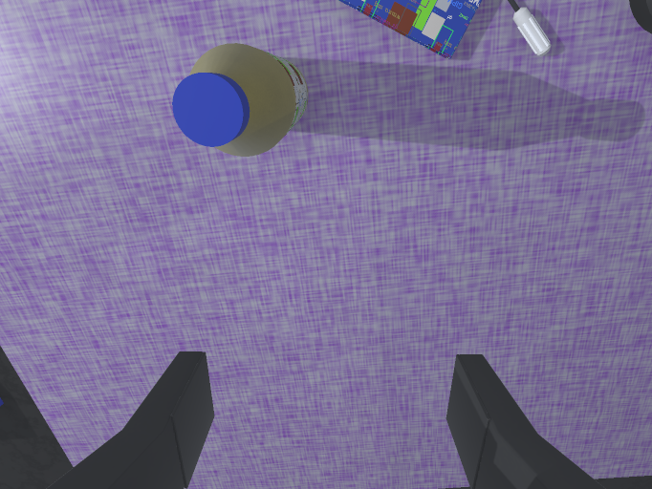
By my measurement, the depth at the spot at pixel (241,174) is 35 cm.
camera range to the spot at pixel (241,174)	35 cm
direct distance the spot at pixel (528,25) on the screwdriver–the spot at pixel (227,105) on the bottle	26 cm
